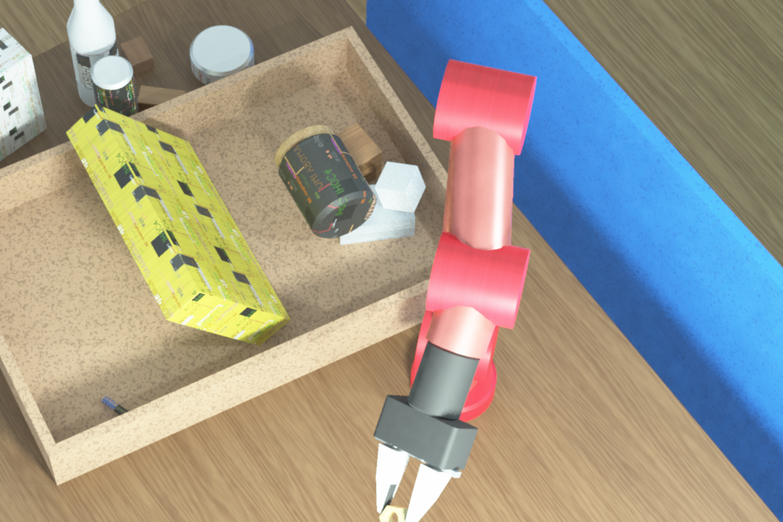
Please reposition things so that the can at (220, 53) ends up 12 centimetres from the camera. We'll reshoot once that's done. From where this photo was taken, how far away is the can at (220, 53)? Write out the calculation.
Actual size ≈ 8.5 cm
Opposite edges: (191, 62), (249, 39)
Apparent size = sqrt((249 - 191)^2 + (62 - 39)^2) = 62 px
Focal length ≈ 2010 px
Depth = focal length * actual size / apparent size = 2010 * 8.5 / 62 = 275.6 cm
